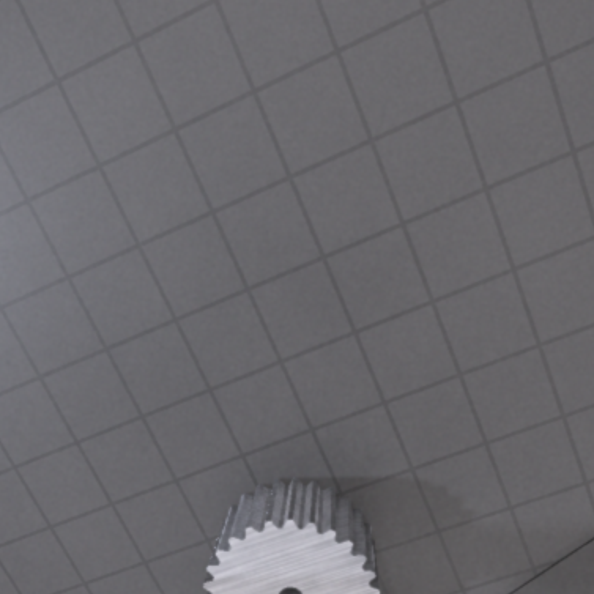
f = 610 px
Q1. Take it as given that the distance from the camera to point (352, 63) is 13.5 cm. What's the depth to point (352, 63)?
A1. 13.5 cm

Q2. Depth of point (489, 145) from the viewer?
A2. ~13.6 cm

